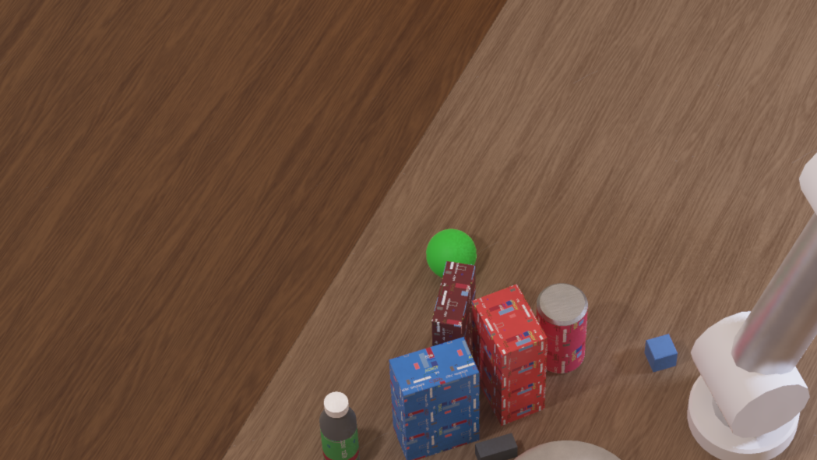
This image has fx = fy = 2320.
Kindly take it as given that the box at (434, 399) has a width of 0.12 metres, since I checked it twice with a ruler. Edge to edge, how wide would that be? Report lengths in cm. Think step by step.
Real size = 12.0 cm, as given
No estimate is needed, so the answer is 12.0 cm.
